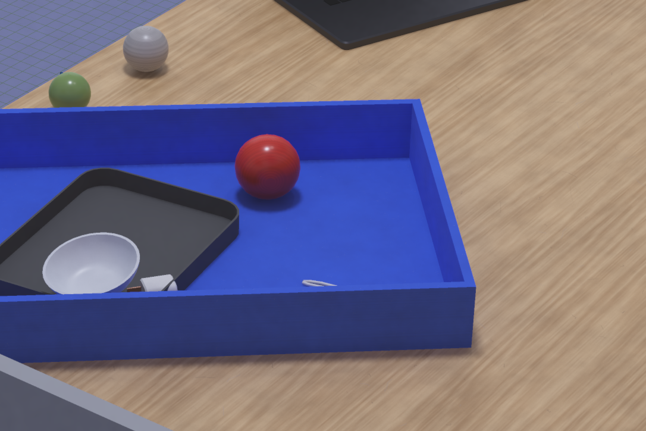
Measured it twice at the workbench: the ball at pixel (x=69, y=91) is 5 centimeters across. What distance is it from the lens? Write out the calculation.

Real size = 5.0 cm (your figure)
Opposite edges: (49, 89), (90, 89)
Apparent size = 90 - 49 = 41 px
Focal length ≈ 2370 px
Distance = focal length · real size / apparent size = 2370 · 5.0 / 41 = 289.0 cm
